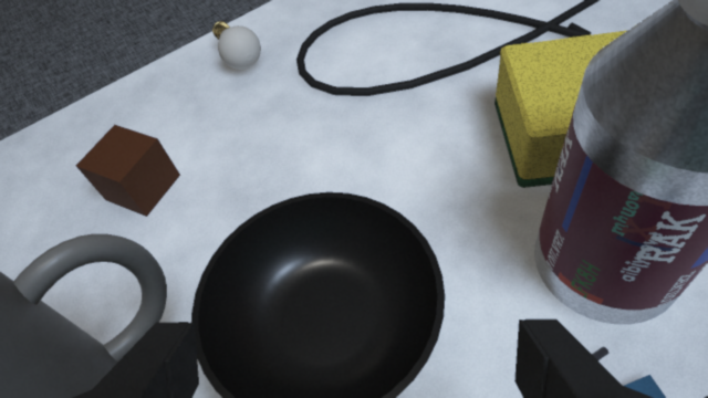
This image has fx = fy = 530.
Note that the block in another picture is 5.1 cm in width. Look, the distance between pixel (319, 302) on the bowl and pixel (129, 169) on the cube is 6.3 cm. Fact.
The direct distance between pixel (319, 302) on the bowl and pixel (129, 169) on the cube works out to 6.3 cm.
